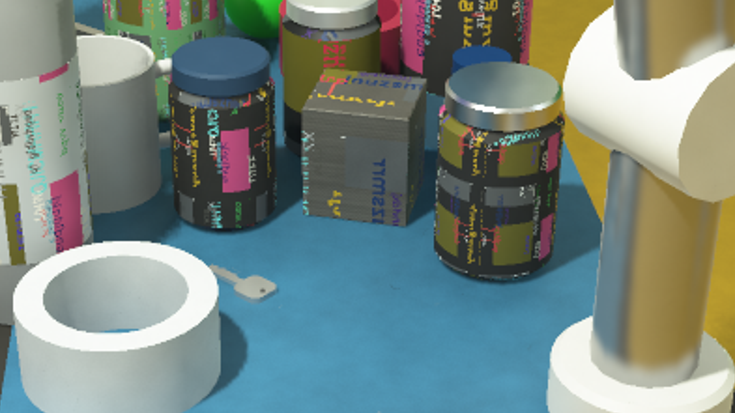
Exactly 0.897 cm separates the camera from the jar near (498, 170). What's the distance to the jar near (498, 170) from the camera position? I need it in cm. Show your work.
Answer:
0.897 cm can't be right, so I'll go by the picture.
True size ≈ 6.9 cm
Opposite edges: (438, 168), (560, 173)
Size in the image = √((560 − 438)² + (173 − 168)²) = 122 px
Focal length ≈ 1580 px
Distance = focal length × true size / size in the image = 1580 × 6.9 / 122 = 89.4 cm
